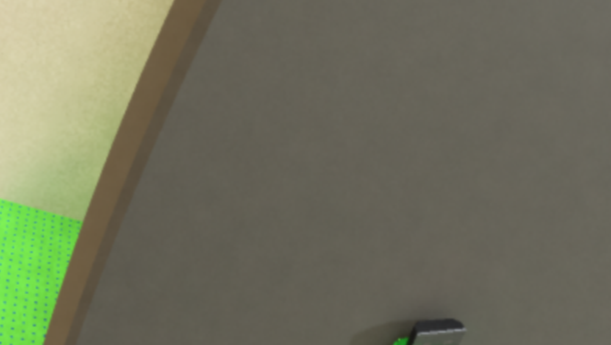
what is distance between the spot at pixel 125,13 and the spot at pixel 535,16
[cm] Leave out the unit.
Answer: 96
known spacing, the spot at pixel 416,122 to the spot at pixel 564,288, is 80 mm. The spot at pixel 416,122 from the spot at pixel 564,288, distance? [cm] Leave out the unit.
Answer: 8
